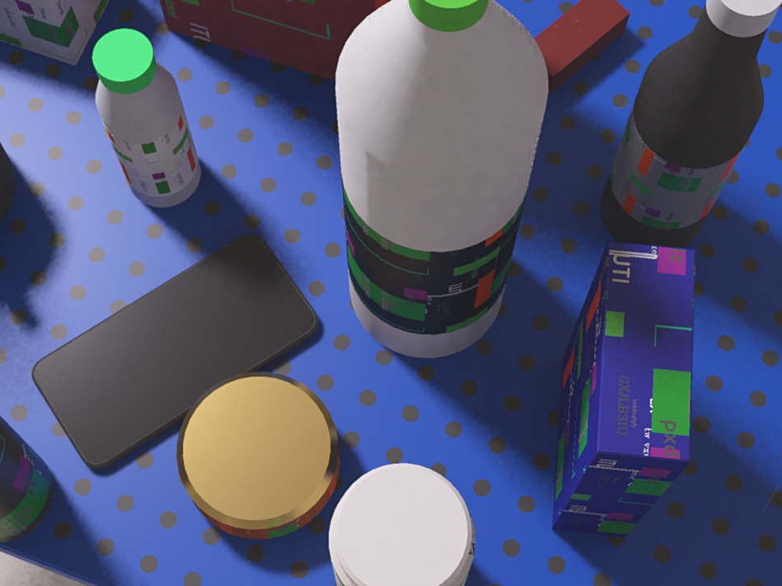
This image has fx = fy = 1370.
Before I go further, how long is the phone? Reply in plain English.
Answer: Around 151 mm long.
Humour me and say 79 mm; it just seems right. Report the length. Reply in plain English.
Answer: I'd put the phone at 151 mm.
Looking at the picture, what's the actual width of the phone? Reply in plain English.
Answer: Around 67 mm across.
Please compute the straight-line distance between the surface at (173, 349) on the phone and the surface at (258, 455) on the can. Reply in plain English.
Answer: My estimate is 89 mm.
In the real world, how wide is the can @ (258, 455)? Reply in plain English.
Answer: It's about 84 mm across.
